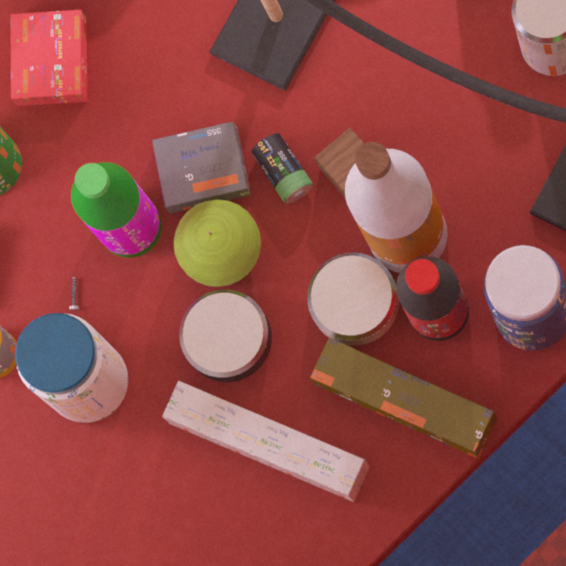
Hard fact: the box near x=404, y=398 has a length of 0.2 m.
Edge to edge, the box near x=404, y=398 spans 0.05 m.
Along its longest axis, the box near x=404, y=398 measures 0.2 m.
